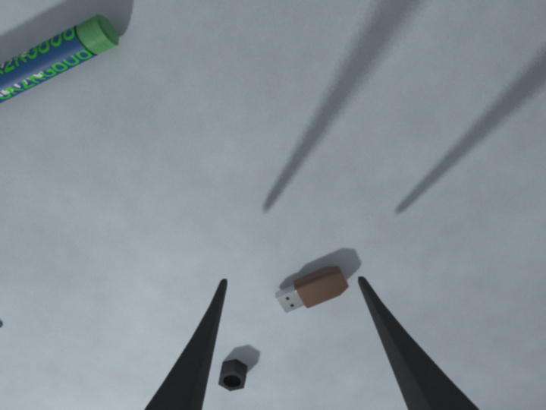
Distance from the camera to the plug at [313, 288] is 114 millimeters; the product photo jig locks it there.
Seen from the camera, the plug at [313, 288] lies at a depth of 114 millimeters.
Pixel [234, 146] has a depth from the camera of 98 millimeters.
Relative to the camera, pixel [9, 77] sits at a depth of 84 millimeters.
